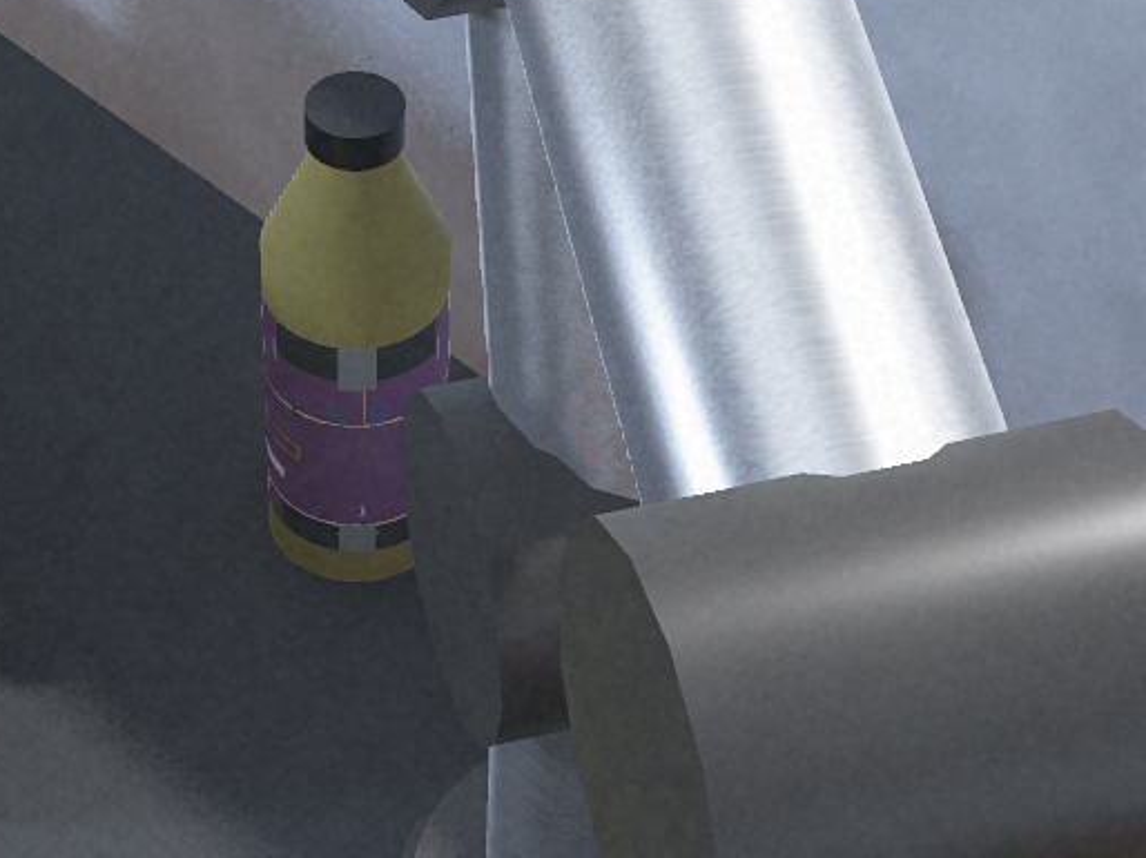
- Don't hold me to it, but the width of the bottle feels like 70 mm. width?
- 57 mm.
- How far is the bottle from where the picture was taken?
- 1013 mm.
